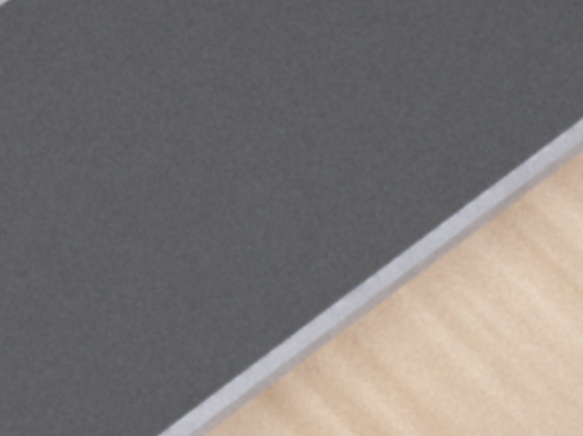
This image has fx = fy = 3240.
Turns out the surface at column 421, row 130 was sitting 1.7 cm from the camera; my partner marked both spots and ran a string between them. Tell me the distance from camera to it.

I think there's been a mix-up: it looks like 45.5 cm, not 1.7 cm.

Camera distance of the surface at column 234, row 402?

About 44.2 cm.

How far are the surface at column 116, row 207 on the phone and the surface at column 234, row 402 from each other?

About 3.2 cm.

